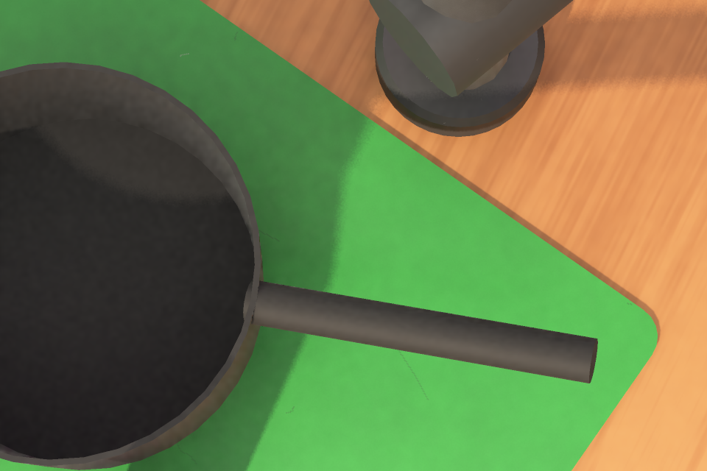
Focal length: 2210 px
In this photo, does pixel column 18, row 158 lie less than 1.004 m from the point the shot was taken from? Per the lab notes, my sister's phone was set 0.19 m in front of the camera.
Nope
